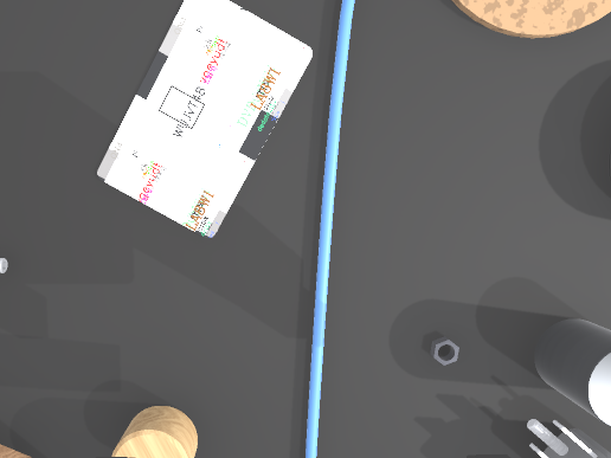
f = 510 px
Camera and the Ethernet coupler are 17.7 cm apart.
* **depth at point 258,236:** 20.9 cm
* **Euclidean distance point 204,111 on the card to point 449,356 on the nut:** 14.2 cm
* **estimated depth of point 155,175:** 20.4 cm
